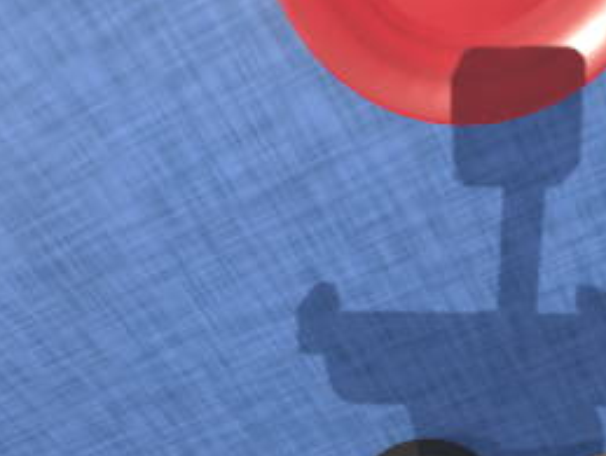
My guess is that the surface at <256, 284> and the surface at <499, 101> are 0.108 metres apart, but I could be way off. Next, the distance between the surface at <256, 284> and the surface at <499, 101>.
Close to 0.168 metres.
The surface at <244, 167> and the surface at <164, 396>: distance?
It comes to 0.162 metres.
